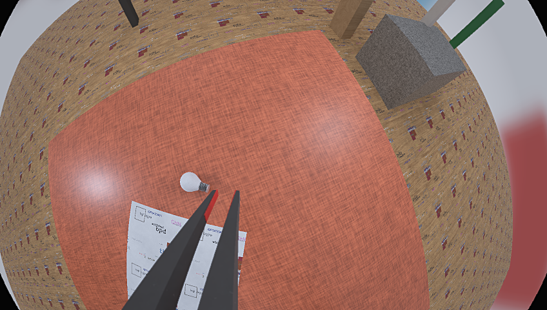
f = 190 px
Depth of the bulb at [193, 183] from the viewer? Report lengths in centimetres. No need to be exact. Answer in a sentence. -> The camera is separated from the bulb at [193, 183] by 25 cm.
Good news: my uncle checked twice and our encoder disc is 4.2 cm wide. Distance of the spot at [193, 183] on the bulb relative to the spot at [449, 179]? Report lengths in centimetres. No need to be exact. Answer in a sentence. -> The segment joining the spot at [193, 183] on the bulb and the spot at [449, 179] has a length of 185 cm.
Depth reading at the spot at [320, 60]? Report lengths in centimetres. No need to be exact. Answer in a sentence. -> Seen from the camera, the spot at [320, 60] lies at a depth of 36 cm.
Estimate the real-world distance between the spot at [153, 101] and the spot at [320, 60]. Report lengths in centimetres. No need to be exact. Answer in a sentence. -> The vector from the spot at [153, 101] to the spot at [320, 60] has a length of 36 cm.
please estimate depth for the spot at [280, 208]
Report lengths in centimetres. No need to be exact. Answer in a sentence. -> Measured from the camera, the spot at [280, 208] is 28 cm away.
